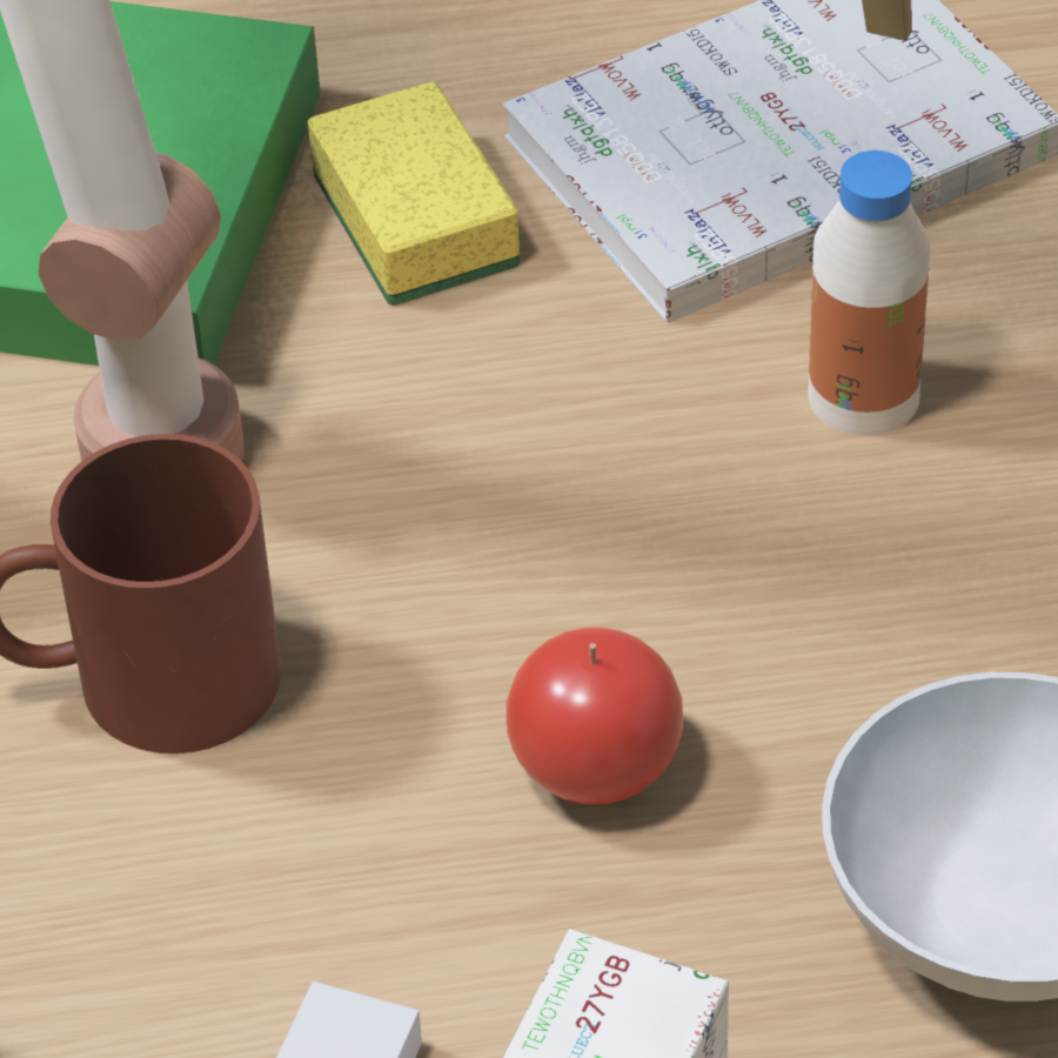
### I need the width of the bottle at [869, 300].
approx. 5 cm

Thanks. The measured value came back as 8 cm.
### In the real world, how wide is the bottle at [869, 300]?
8 cm

